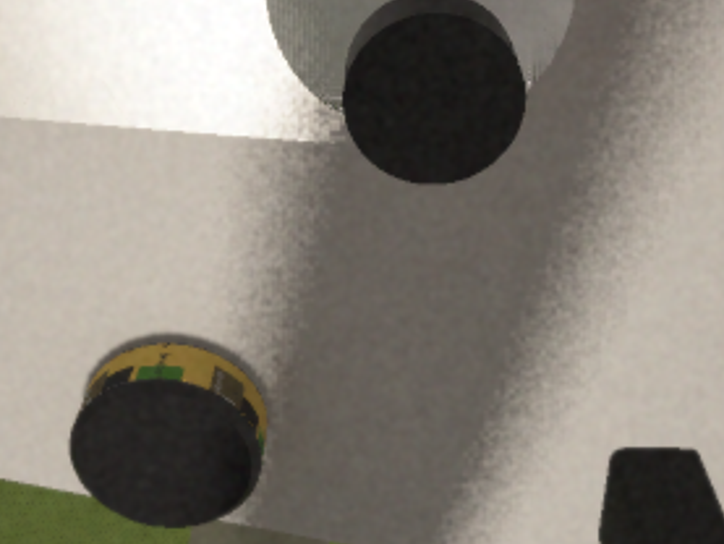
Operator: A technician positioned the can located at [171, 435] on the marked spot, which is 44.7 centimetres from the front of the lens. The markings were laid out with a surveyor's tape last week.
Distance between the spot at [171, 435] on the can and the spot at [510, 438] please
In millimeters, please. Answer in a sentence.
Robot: It comes to 160 millimetres.
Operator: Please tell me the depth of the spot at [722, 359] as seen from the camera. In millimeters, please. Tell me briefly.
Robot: 465 millimetres from the camera.
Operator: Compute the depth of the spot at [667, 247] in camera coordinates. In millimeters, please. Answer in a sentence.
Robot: The depth is 436 millimetres.
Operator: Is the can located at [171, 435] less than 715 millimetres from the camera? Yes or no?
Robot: yes
